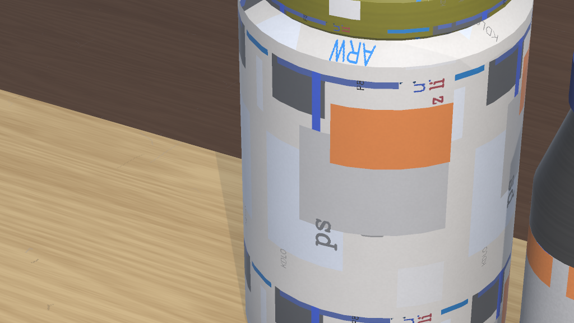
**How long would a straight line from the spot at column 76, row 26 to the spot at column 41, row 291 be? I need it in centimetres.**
175.5 centimetres.

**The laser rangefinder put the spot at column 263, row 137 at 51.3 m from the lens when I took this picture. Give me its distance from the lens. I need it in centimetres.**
I think there's been a mix-up: it looks like 51.3 centimetres, not 51.3 m.

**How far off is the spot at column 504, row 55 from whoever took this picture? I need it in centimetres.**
49.2 centimetres.

